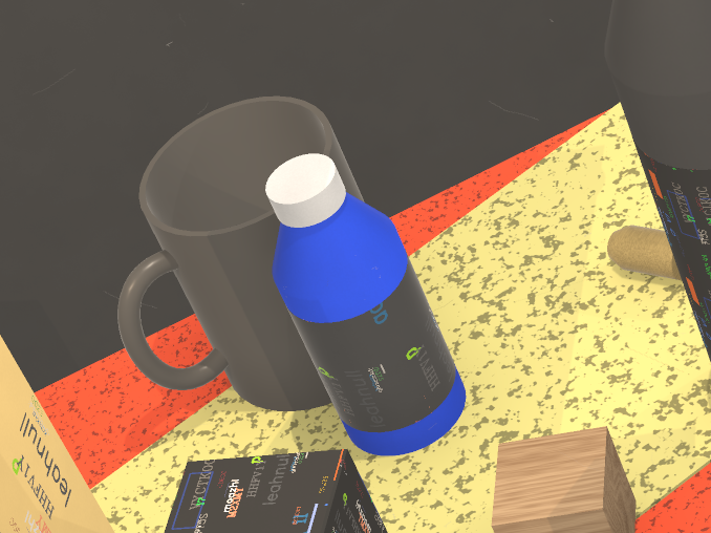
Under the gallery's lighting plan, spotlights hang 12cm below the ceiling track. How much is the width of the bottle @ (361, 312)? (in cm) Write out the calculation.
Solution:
Distance from the camera ≈ 113.2 cm
Endpoints: (297, 331), (415, 276)
Apparent span = sqrt((415 - 297)^2 + (331 - 276)^2) = 130 px
Focal length ≈ 2730 px
True span = distance from the camera * apparent span / focal length = 113.2 * 130 / 2730 = 5.4 cm
